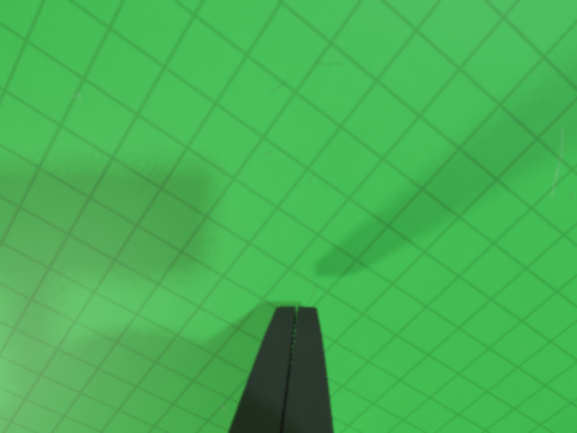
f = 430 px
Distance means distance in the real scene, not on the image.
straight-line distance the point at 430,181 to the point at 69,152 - 11 cm
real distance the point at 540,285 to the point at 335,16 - 11 cm
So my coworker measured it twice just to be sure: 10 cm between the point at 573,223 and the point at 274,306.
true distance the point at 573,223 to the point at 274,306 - 10 cm
